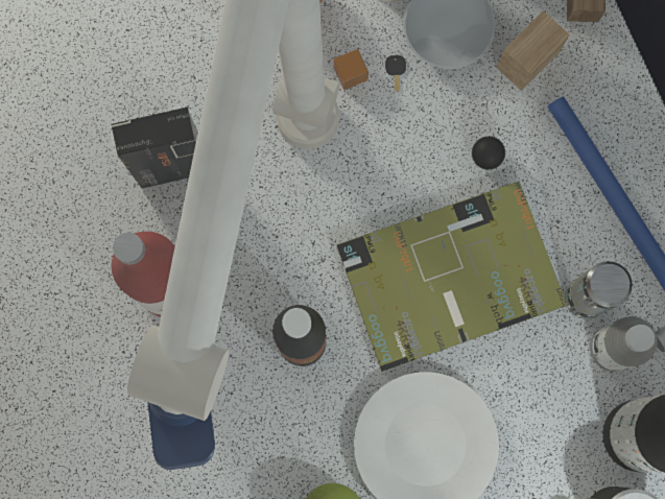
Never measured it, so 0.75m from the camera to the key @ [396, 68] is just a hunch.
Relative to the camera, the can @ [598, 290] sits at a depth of 1.33m.
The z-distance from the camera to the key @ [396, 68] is 1.51m.
